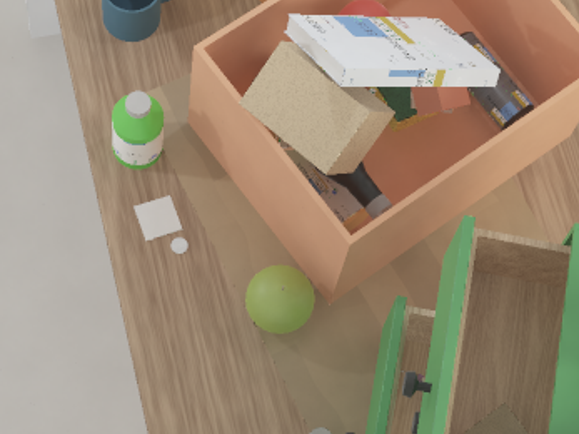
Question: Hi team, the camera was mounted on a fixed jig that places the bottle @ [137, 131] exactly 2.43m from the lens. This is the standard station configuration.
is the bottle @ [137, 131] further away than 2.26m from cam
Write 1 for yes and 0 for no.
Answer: 1

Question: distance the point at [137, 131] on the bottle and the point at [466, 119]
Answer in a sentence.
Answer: A string stretched from the point at [137, 131] on the bottle to the point at [466, 119] would measure 0.49m.

